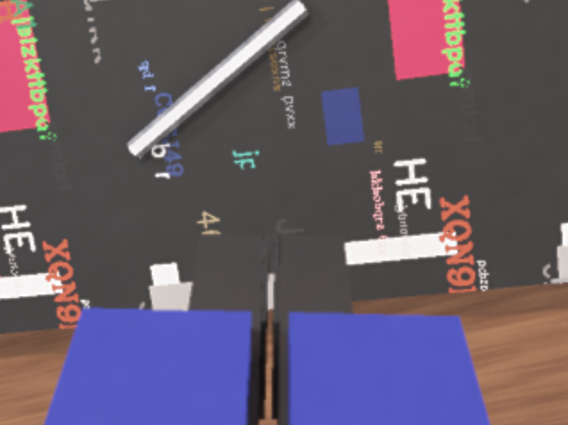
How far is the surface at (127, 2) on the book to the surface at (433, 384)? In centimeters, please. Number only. 13.2
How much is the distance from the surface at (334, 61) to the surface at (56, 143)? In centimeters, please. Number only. 7
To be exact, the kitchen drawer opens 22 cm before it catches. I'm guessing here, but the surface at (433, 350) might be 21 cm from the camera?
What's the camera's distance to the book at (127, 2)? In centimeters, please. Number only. 18.2
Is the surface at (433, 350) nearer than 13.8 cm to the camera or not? Yes.
